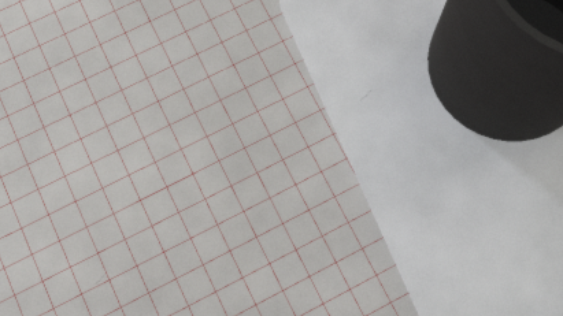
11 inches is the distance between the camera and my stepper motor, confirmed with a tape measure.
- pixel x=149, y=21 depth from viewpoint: 12 inches
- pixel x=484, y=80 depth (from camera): 9 inches
